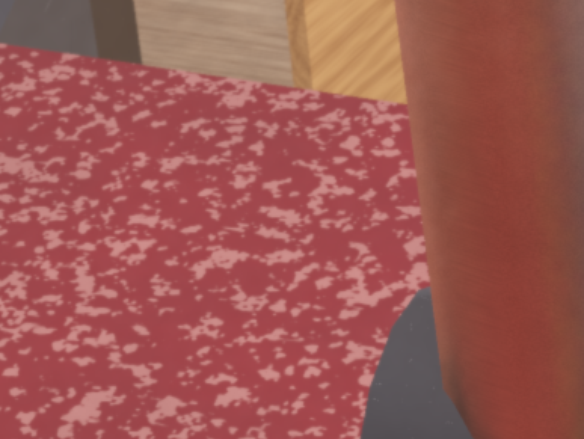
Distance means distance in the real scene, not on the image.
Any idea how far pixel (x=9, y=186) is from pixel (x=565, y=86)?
56.6 cm

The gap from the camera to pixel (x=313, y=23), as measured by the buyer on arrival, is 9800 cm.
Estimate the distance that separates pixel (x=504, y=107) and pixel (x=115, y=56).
146.8 cm

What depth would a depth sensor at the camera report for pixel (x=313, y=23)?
That 9800 cm doesn't fit this picture. I'd estimate 183.1 cm.

